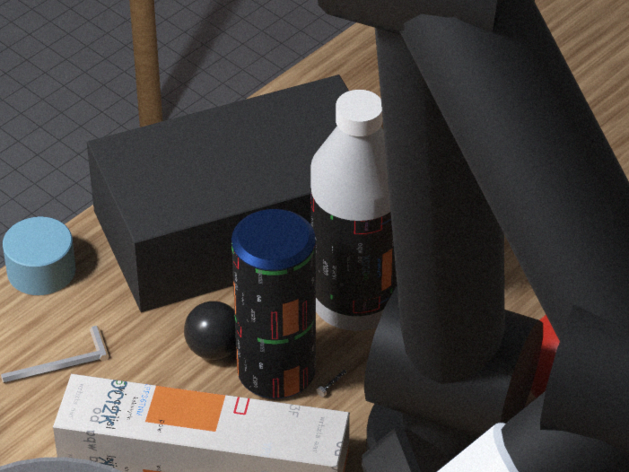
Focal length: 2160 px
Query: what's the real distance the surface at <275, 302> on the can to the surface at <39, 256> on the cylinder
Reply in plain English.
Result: About 21 centimetres, straight-line.
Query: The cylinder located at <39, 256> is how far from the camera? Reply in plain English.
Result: 149 centimetres, roughly.
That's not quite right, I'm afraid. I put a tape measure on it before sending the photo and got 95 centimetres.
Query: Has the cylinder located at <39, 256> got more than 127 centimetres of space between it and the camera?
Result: no
